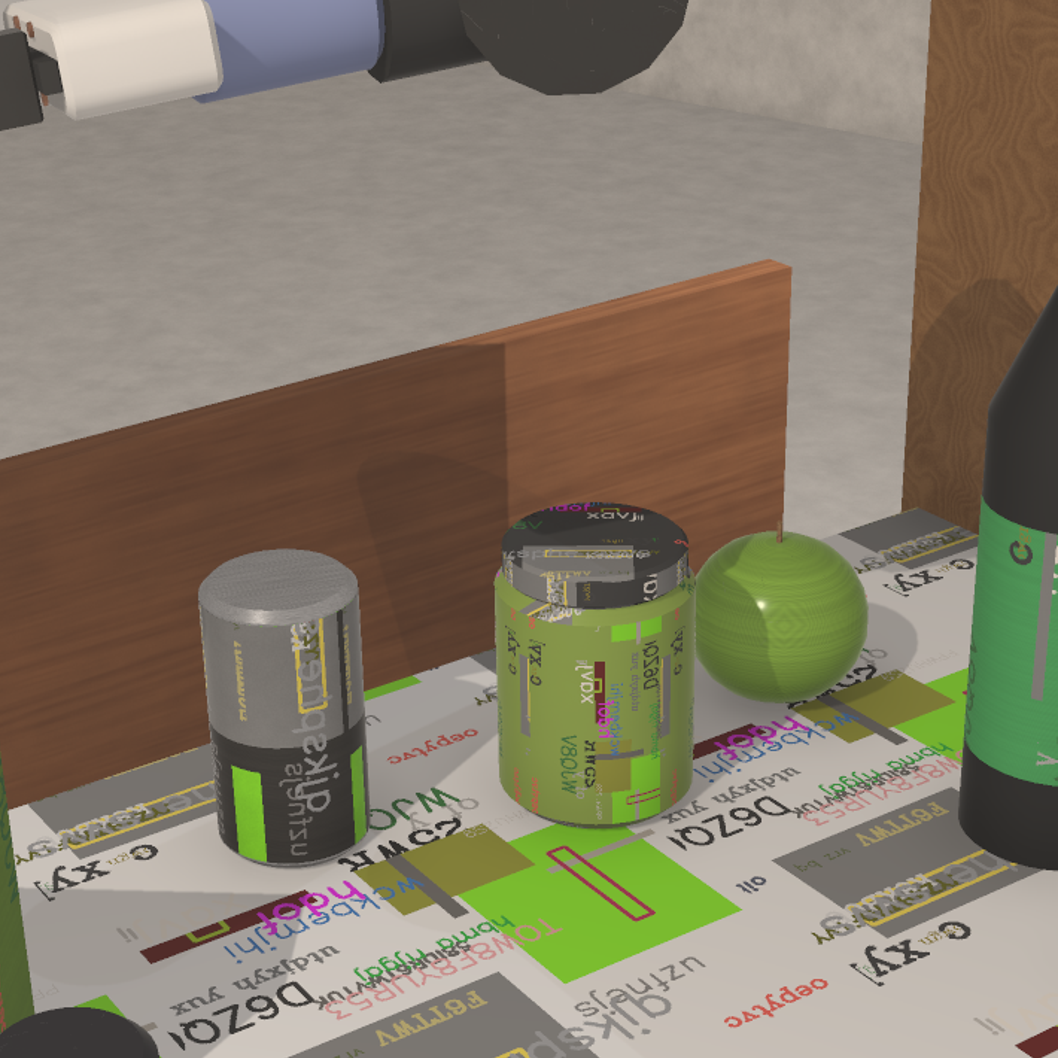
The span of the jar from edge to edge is 3.2 inches.
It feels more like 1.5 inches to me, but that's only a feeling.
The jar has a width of 3.2 inches.
